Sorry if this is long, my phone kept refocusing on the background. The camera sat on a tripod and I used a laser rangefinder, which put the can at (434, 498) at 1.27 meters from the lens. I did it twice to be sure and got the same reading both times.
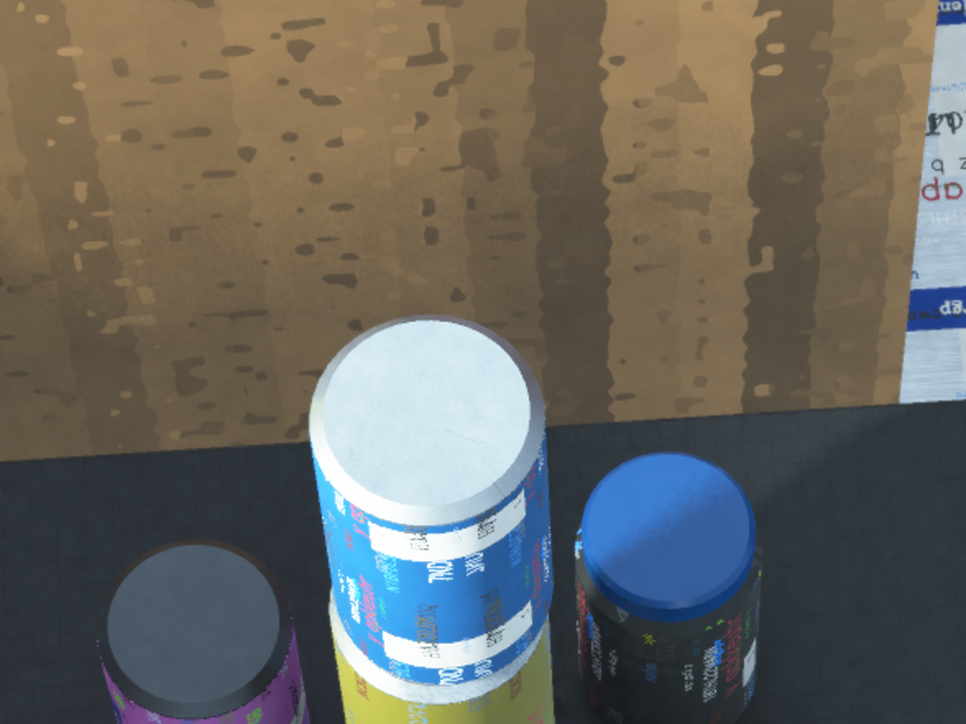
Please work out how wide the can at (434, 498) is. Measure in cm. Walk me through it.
Depth: about 127.0 cm, as given
Edges: (321, 509), (547, 490)
Apparent size = sqrt((547 - 321)^2 + (509 - 490)^2) = 227 px
Focal length: about 4850 px
Physical size = depth * apparent size / focal length = 127.0 * 227 / 4850 = 5.9 cm
